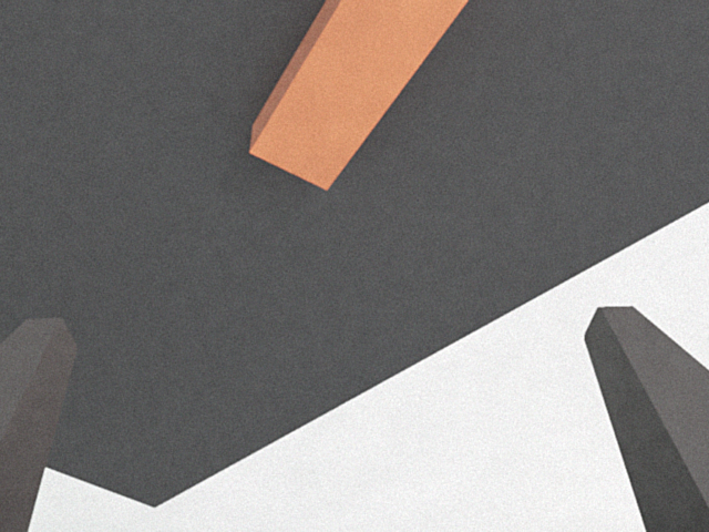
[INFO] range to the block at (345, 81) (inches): 7.8
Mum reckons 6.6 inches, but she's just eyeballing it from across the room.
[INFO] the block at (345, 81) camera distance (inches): 7.8
